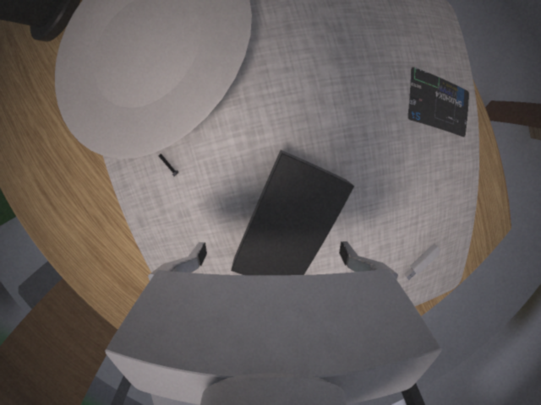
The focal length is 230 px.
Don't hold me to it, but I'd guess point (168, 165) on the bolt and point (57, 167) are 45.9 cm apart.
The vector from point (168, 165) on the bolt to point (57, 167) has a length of 16.9 cm.
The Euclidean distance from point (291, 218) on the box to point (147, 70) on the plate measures 18.3 cm.
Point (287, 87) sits 17 cm from the camera.
